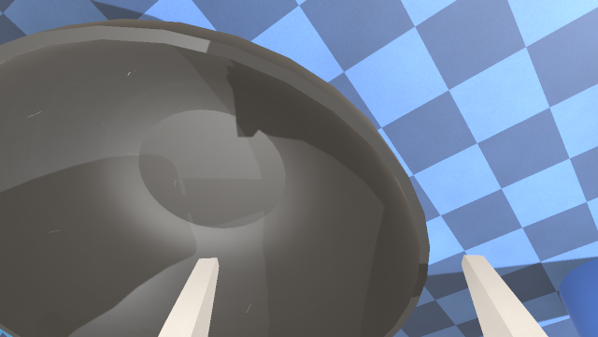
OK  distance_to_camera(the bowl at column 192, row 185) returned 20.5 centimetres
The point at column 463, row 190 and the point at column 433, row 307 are 9.9 centimetres apart.
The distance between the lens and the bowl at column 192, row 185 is 20.5 centimetres.
